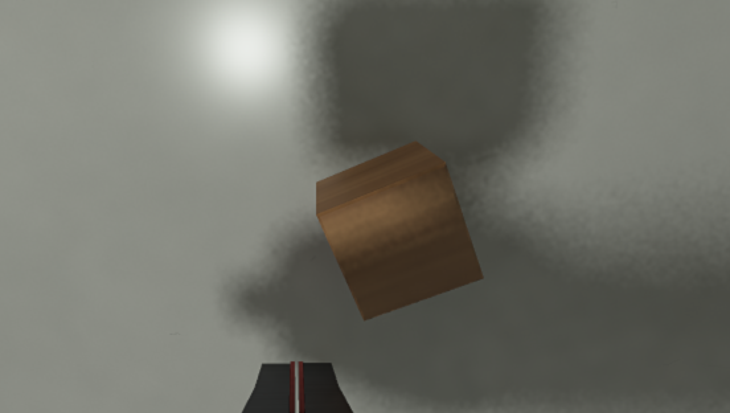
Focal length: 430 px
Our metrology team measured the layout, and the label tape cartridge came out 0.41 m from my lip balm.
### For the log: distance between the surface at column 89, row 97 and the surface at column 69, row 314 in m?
approx 0.074 meters

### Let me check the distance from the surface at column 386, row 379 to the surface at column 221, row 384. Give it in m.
Estimated: 0.059 meters.

